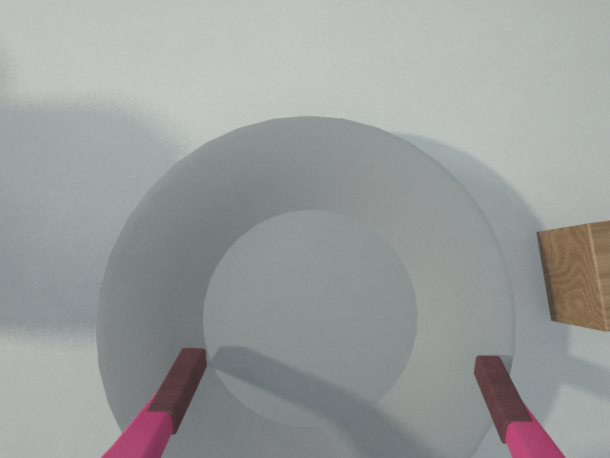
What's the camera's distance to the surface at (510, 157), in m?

The range from the camera to the surface at (510, 157) is 0.196 metres.

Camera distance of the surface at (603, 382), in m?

The camera depth at the surface at (603, 382) is 0.188 metres.

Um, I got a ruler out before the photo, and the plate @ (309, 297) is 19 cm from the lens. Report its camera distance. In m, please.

Measured from the camera, the plate @ (309, 297) is 0.19 metres away.

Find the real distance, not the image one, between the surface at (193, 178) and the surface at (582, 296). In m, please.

The distance from the surface at (193, 178) to the surface at (582, 296) is 0.148 metres.

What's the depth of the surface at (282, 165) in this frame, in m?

The camera depth at the surface at (282, 165) is 0.185 metres.

